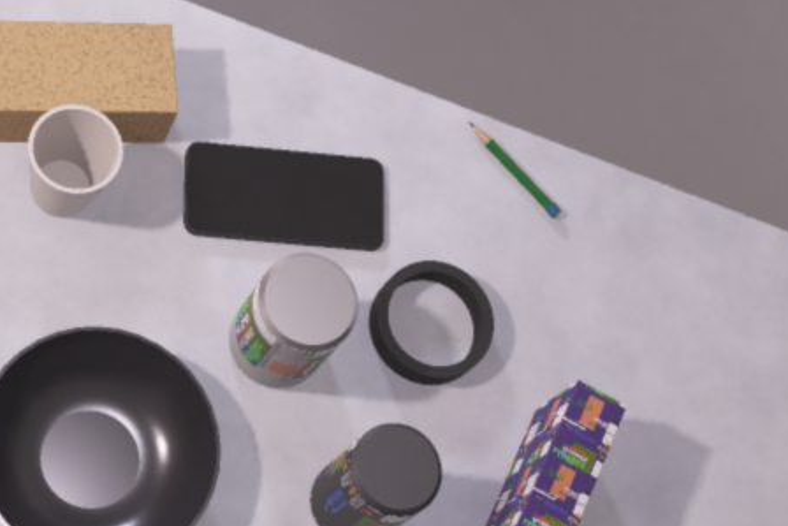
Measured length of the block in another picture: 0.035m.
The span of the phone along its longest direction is 0.16m.
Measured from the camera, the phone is 1.5m away.
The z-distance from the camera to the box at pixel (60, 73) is 1.44m.
